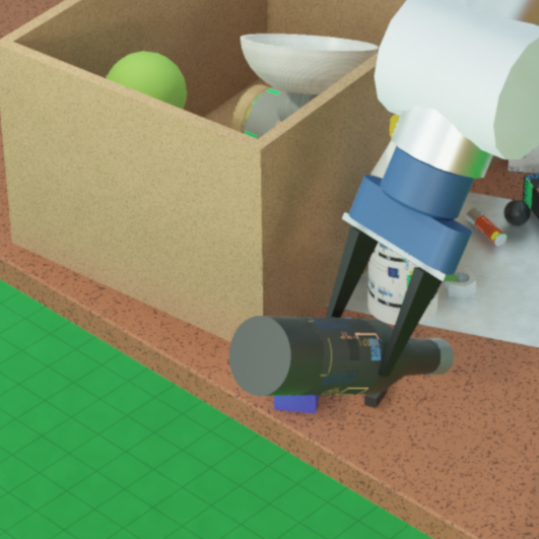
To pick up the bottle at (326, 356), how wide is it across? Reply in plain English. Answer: The bottle at (326, 356) measures 0.06 m across.
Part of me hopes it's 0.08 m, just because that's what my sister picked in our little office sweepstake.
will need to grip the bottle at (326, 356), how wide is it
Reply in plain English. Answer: Measured across, the bottle at (326, 356) comes to 0.06 m.
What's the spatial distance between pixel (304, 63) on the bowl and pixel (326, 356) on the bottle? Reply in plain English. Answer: Taking depth into account, pixel (304, 63) on the bowl and pixel (326, 356) on the bottle are 0.46 m apart.
